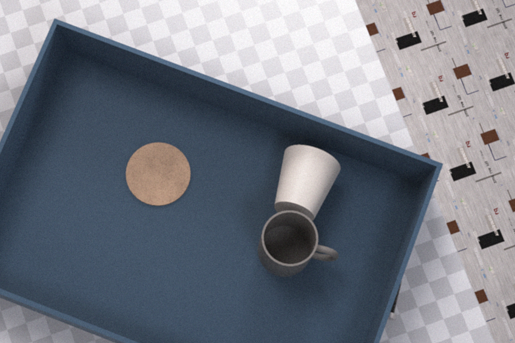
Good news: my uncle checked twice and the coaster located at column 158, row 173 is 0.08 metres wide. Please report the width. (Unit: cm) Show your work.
Actual size = 8.0 cm (given)
Answer: 8.0 cm
